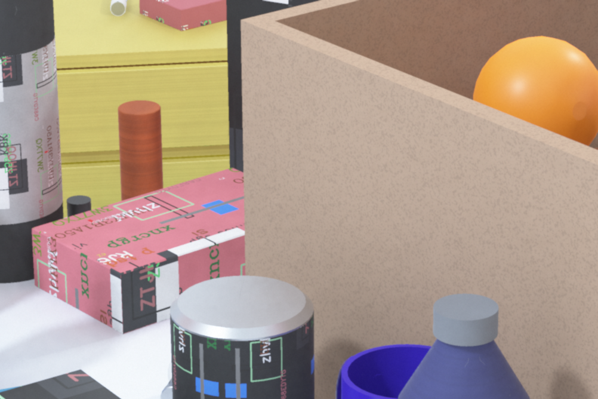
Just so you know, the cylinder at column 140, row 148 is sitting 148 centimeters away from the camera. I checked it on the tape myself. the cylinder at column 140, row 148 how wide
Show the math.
Depth ≈ 148.0 cm, as given
Opposite edges: (119, 151), (161, 149)
Size in pixels = √((161 - 119)² + (151 - 149)²) = 42 px
Focal length ≈ 2560 px
True size = depth × size in pixels / focal length = 148.0 × 42 / 2560 = 2.4 cm
